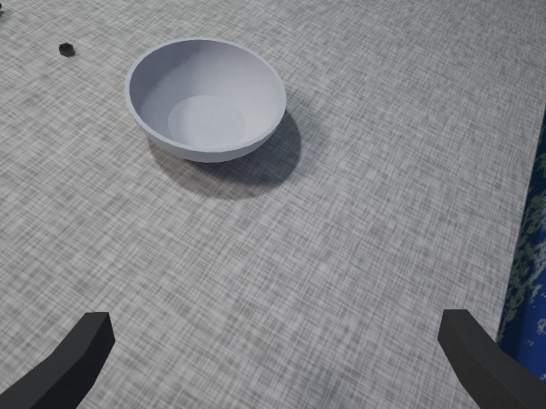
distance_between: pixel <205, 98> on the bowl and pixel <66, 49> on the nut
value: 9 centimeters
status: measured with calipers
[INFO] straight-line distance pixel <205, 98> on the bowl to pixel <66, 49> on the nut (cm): 9
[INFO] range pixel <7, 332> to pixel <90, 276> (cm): 4
